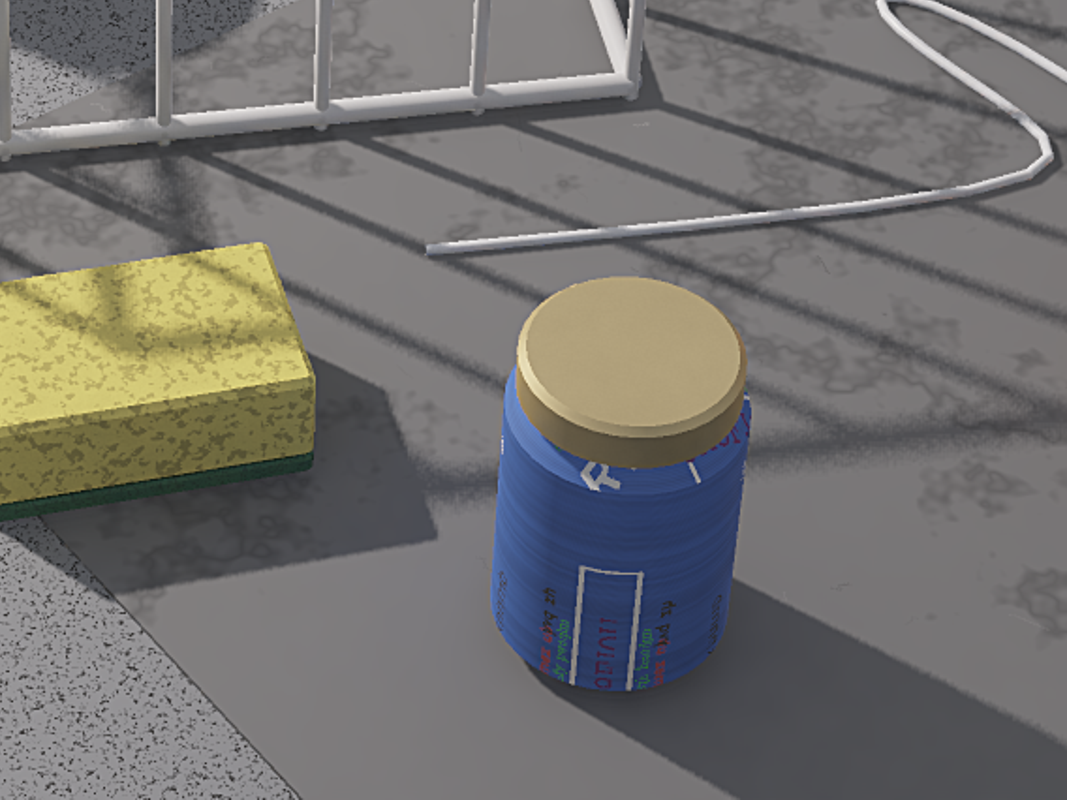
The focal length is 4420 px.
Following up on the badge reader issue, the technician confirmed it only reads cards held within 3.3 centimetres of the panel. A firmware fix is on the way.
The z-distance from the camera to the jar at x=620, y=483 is 112.2 centimetres.
